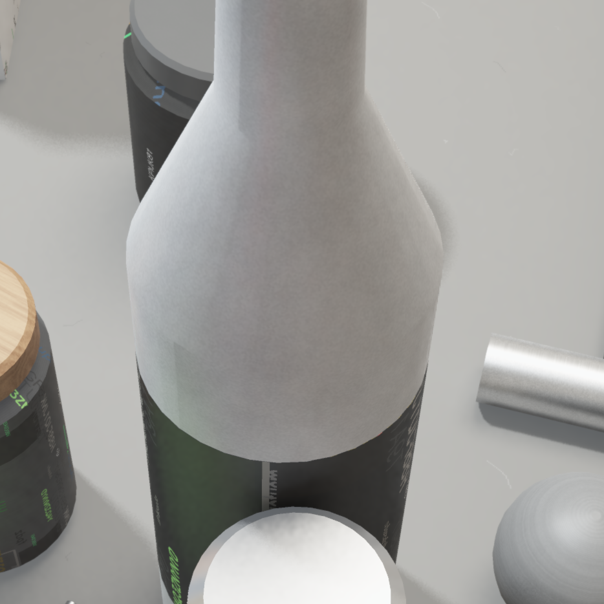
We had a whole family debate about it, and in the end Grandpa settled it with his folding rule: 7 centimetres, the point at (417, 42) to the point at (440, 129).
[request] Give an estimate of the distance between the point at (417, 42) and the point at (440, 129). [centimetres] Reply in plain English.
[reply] The segment joining the point at (417, 42) and the point at (440, 129) has a length of 7 centimetres.
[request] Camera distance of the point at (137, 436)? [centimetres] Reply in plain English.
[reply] The distance between the lens and the point at (137, 436) is 64 centimetres.
